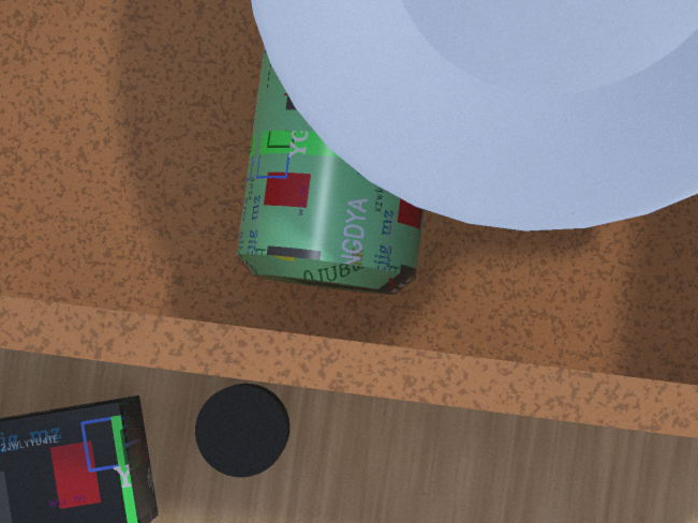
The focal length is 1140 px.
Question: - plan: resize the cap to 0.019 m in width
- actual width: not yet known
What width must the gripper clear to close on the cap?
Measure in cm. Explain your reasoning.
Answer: Distance from the camera ≈ 40.1 cm
Endpoints: (208, 463), (276, 396)
Size in the image = √((276 - 208)² + (463 - 396)²) = 95 px
Real size = distance from the camera × size in the image / focal length = 40.1 × 95 / 1140 = 3.3 cm
